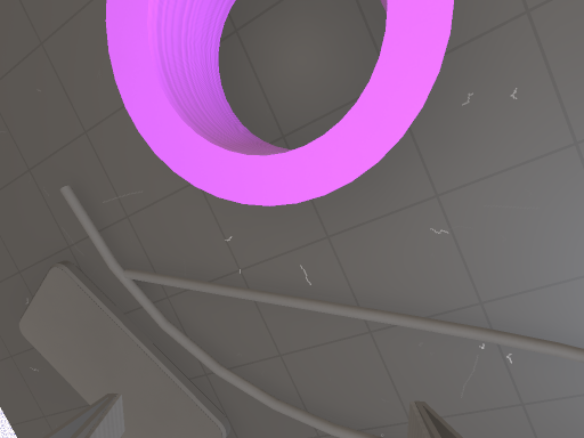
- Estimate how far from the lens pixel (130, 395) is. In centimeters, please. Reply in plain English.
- The depth is 21.3 centimetres.
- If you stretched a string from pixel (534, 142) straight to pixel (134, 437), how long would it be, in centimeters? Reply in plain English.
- Approximately 26.7 centimetres.
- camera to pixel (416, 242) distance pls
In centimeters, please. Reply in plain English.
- Depth: 15.3 centimetres.
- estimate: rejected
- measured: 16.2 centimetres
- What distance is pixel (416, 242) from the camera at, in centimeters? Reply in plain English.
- 16.2 centimetres, going by the figure you gave.
